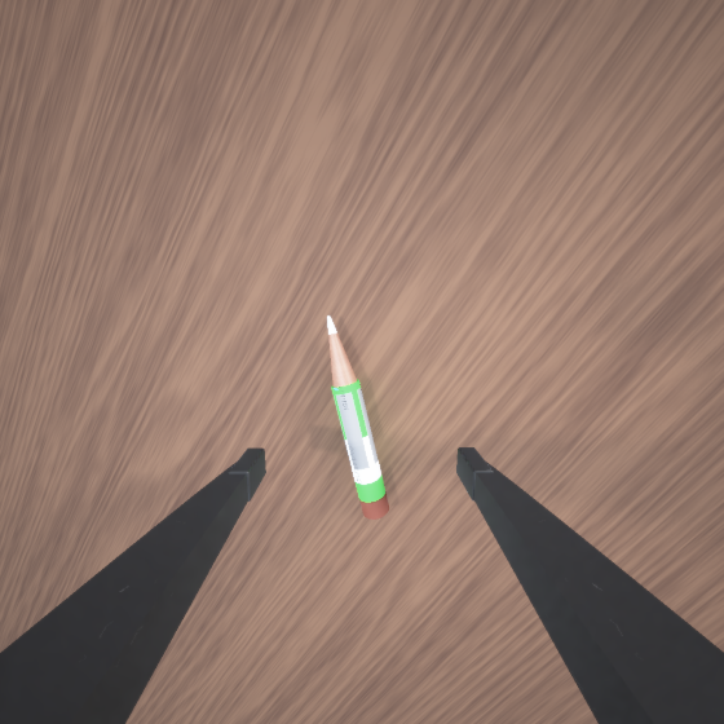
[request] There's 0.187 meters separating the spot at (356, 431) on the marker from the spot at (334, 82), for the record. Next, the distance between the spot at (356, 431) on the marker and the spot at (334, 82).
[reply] 0.187 meters
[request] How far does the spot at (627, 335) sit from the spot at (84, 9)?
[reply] 0.352 meters
